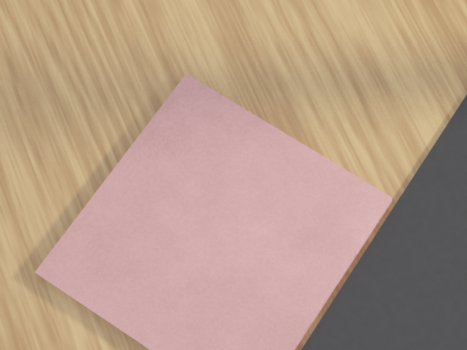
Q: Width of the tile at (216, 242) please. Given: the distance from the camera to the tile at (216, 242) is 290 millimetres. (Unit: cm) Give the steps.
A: Distance from the camera ≈ 29.0 cm, as given
Opposite edges: (113, 169), (322, 307)
Apparent size = √((322 - 113)² + (307 - 169)²) = 250 px
Focal length ≈ 740 px
Physical size = distance from the camera × apparent size / focal length = 29.0 × 250 / 740 = 9.8 cm
